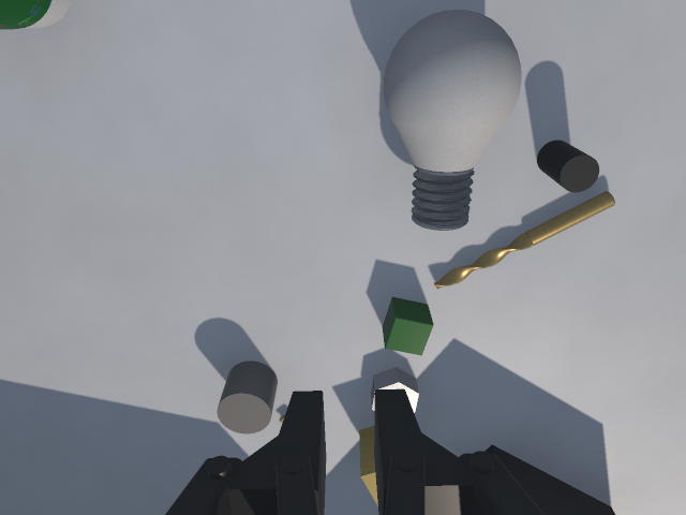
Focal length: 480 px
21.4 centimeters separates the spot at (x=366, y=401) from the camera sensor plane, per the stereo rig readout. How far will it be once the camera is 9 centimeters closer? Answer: 12.4 centimeters.
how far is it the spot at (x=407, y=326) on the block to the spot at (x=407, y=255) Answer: 2.7 centimeters.
